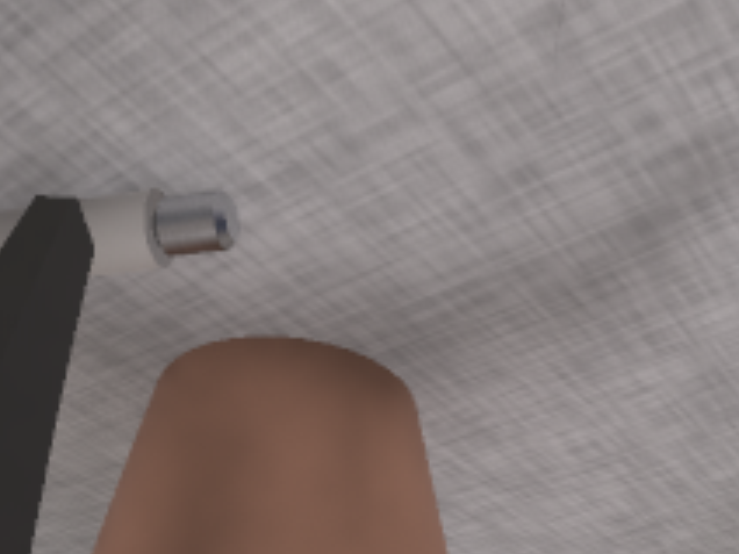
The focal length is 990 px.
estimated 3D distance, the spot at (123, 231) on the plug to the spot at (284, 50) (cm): 4.4
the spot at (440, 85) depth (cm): 15.7
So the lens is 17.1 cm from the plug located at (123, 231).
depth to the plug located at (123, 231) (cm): 17.1
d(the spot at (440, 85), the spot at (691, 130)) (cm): 4.5
